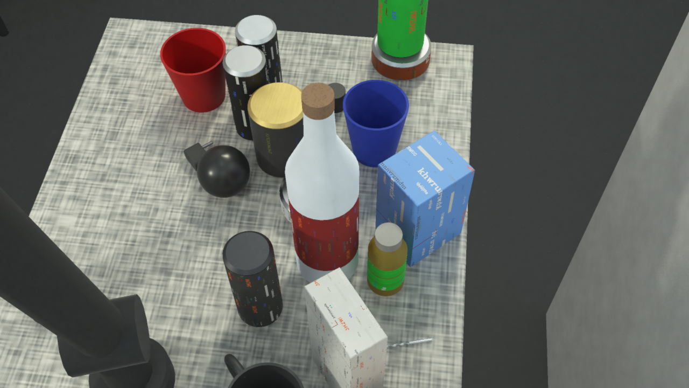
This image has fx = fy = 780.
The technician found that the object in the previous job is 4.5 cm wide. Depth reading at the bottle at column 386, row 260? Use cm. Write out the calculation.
Actual size ≈ 4.2 cm
Endpoints: (368, 258), (406, 260)
Size in pixels = sqrt((406 - 368)^2 + (260 - 258)^2) = 38 px
Distance from the camera = focal length * actual size / size in pixels = 780 * 4.2 / 38 = 86.2 cm
